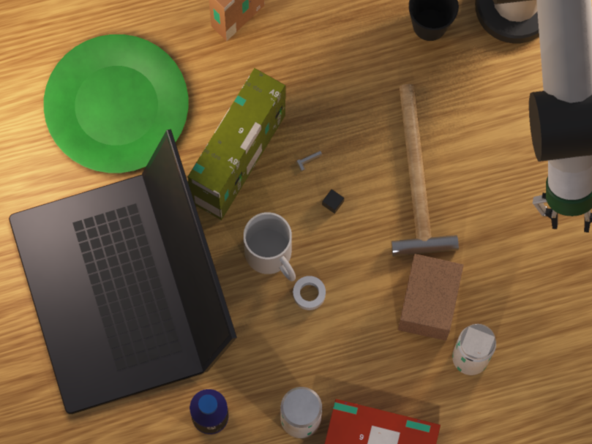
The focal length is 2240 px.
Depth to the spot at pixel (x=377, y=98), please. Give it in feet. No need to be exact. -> Maybe 13 ft.
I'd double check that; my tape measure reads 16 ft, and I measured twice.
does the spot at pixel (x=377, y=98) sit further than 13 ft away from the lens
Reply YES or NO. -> YES
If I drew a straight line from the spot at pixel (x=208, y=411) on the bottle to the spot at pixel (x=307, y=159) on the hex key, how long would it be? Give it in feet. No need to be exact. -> Straight line: 2 ft.
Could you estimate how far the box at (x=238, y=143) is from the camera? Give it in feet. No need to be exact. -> 15 ft.
